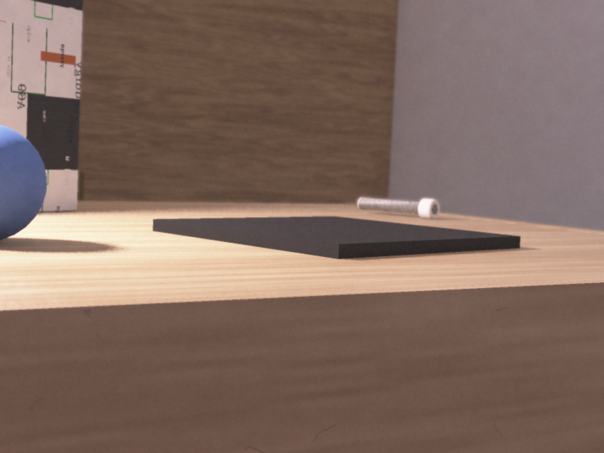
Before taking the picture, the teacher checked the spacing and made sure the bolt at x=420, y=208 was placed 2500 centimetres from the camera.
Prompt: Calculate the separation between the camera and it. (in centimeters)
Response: Roughly 44.9 centimetres. The 2500 centimetres figure must have the wrong number or unit.

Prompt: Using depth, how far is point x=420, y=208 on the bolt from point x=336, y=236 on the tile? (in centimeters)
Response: ~16.9 centimetres.

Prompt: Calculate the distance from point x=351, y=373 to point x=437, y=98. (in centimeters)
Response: ~406.5 centimetres.

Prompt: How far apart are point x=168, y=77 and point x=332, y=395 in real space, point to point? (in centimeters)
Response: ~363.8 centimetres.

